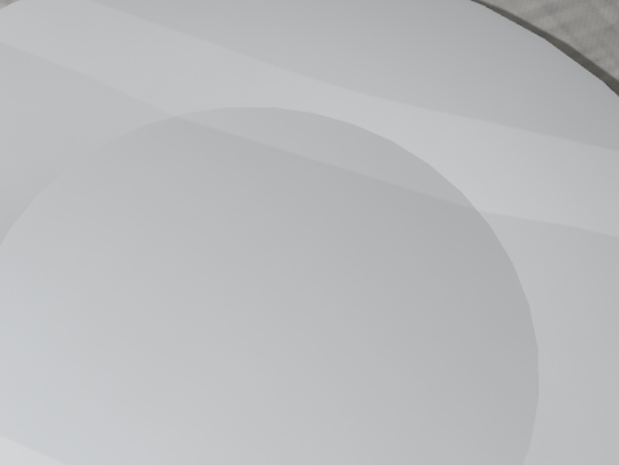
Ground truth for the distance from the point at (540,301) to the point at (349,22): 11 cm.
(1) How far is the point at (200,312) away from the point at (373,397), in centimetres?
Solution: 5.3
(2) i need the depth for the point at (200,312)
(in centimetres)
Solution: 22.6
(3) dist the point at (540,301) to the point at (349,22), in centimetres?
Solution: 11
